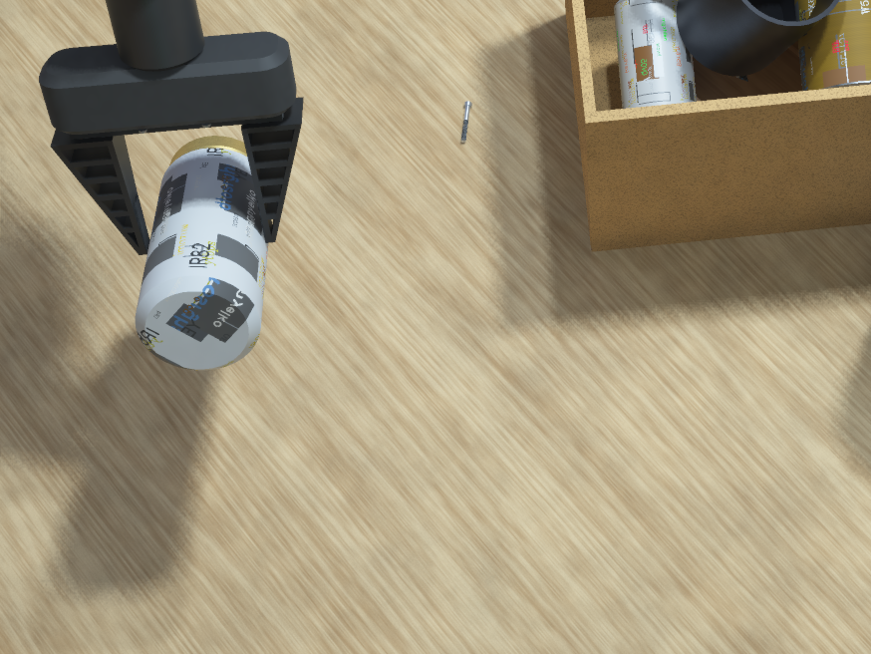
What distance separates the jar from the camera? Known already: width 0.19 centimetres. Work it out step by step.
0.19 centimetres can't be right, so I'll go by the picture.
True size ≈ 6.5 cm
Edges: (149, 241), (266, 264)
Size in the image = √((266 - 149)² + (264 - 241)²) = 119 px
Focal length ≈ 1510 px
Depth = focal length · true size / size in the image = 1510 · 6.5 / 119 = 82.5 cm
